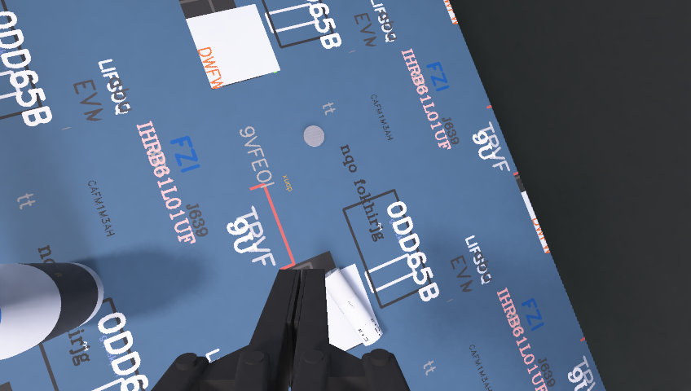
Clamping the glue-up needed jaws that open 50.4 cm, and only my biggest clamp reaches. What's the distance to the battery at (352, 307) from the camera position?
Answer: ~35.3 cm
